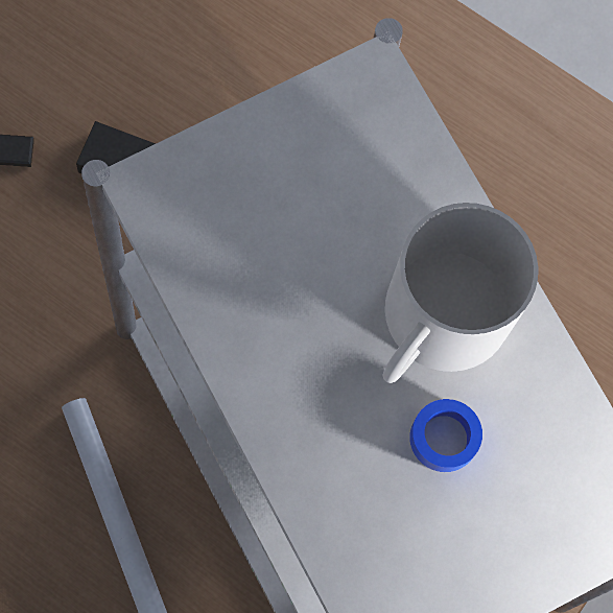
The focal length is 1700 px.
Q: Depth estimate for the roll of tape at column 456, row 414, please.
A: Estimated at 1177 millimetres.
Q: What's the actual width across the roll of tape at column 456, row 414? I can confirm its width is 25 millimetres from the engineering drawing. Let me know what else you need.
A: According to the information above, 25 millimetres.
